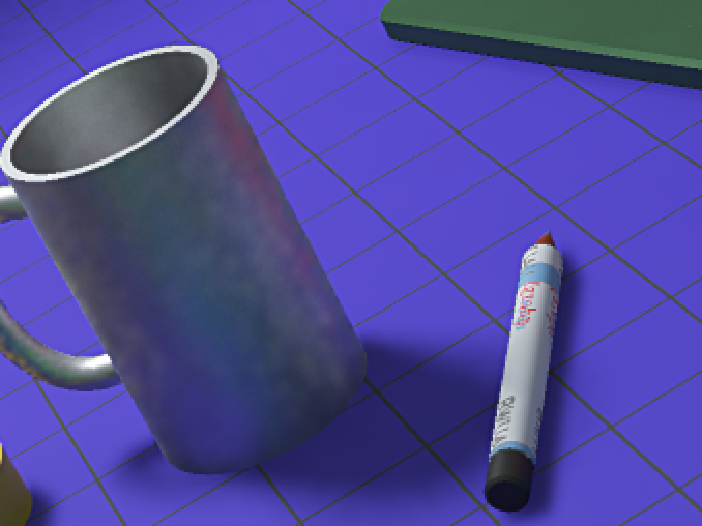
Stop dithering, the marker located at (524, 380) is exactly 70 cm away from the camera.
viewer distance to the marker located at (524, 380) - 70 cm.
